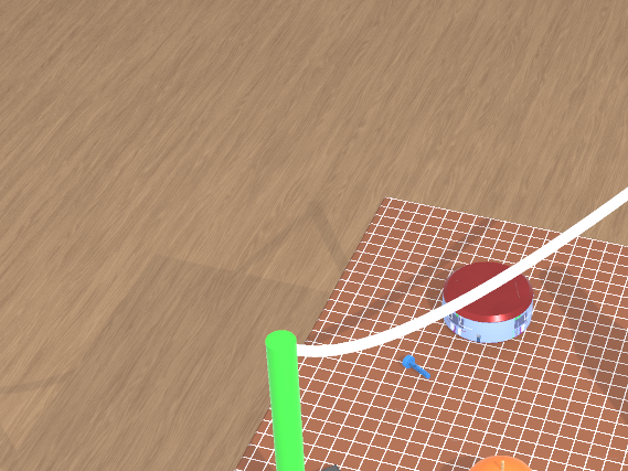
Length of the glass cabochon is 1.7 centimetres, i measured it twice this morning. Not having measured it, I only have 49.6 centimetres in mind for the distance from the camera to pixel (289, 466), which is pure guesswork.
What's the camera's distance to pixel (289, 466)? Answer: 115.8 centimetres
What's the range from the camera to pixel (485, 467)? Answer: 117.3 centimetres
